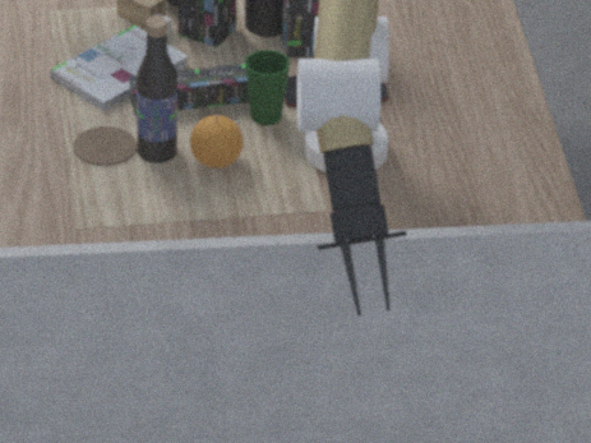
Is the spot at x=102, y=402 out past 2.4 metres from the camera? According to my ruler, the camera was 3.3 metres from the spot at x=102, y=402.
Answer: Yes.
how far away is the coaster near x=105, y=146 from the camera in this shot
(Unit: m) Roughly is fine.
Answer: 3.6 metres.
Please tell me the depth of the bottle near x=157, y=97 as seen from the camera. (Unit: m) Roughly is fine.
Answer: 3.5 metres.
